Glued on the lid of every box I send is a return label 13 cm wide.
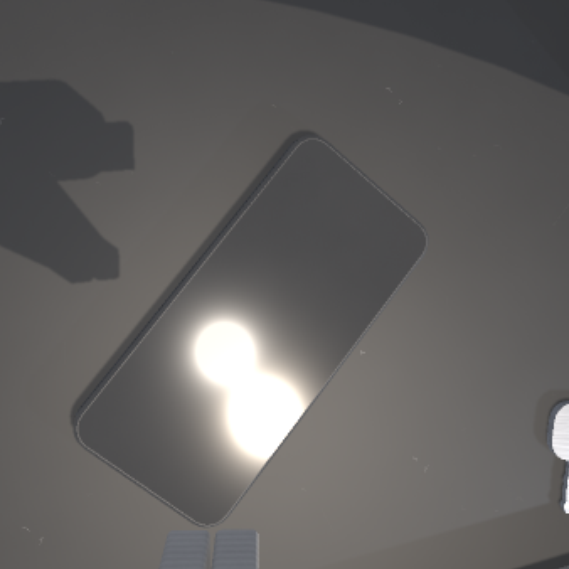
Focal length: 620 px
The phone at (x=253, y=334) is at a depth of 26.1 cm.
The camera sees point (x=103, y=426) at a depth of 25.1 cm.
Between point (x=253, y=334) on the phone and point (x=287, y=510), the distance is 8.2 cm.
